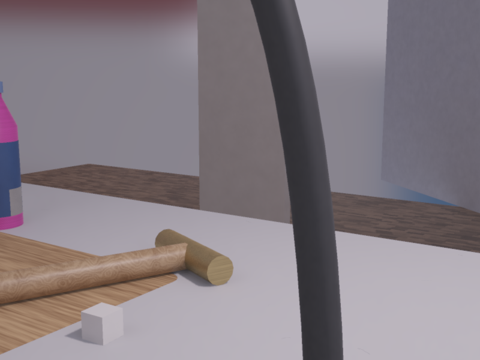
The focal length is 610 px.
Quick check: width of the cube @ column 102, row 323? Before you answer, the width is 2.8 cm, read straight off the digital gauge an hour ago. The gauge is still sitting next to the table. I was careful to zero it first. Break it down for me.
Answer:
Real span ≈ 2.8 cm (given)
No estimate is needed, so the answer is 2.8 cm.
